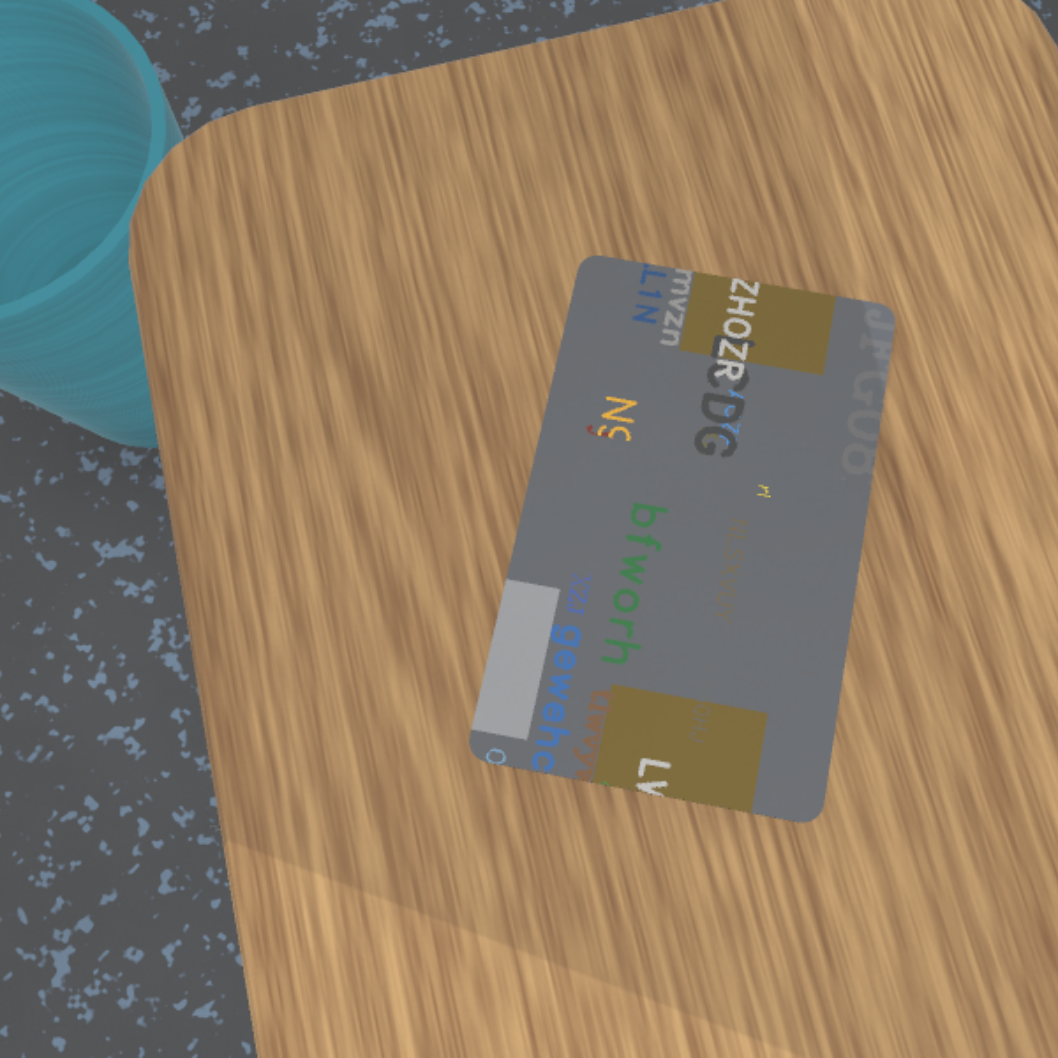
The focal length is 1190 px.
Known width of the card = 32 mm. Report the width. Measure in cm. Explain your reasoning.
Physical span = 3.2 cm (as stated)
There's nothing to calculate: the width is 3.2 cm.
